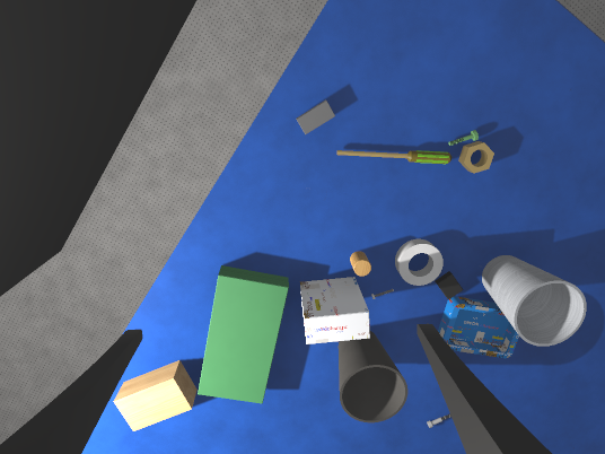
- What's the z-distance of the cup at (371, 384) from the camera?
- 0.58 metres.
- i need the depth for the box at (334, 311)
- 0.501 metres.
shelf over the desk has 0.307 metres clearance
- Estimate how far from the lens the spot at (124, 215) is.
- 1.457 metres.
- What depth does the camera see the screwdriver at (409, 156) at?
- 0.532 metres.
